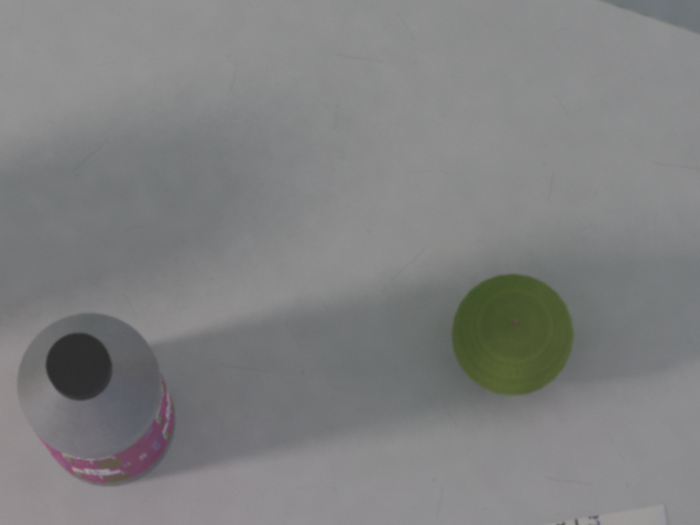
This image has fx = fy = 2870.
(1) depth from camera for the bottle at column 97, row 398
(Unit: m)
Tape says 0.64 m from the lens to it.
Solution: Depth: 0.64 m.
